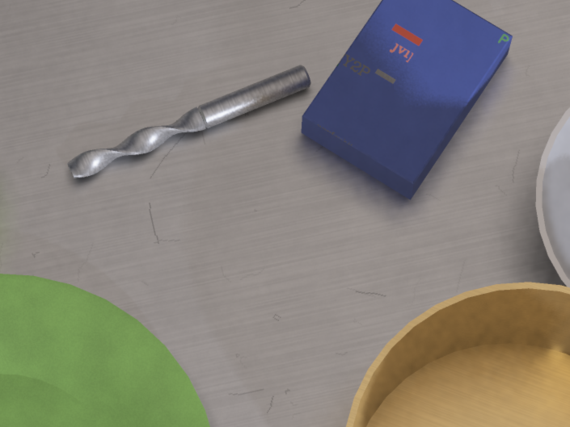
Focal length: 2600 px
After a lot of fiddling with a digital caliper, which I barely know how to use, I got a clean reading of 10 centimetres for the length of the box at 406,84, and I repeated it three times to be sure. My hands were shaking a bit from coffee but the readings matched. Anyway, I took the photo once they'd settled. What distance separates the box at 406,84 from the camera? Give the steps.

Actual size ≈ 10.0 cm, as given
Opposite edges: (352, 163), (459, 4)
Size in the image = √((459 - 352)² + (163 - 4)²) = 192 px
Depth = focal length × actual size / size in the image = 2600 × 10.0 / 192 = 135.4 cm
